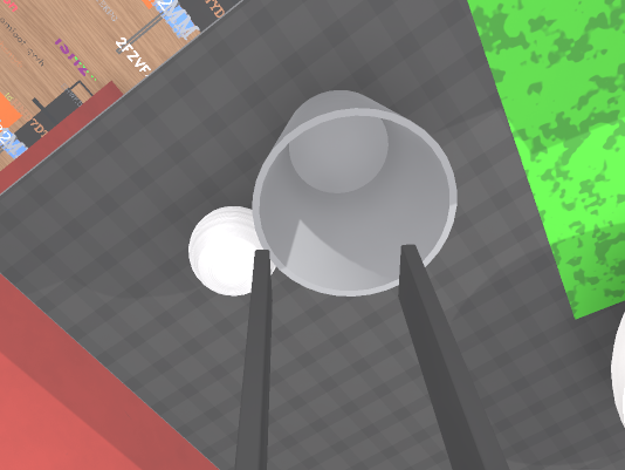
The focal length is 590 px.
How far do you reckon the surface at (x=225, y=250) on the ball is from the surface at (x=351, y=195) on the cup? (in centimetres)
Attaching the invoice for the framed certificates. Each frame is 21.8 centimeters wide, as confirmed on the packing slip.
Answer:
8 centimeters
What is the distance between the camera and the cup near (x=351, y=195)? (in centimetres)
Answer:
33.5 centimeters
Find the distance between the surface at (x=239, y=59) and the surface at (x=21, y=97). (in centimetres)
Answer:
83.1 centimeters
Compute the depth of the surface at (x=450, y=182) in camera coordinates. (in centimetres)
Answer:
24.7 centimeters
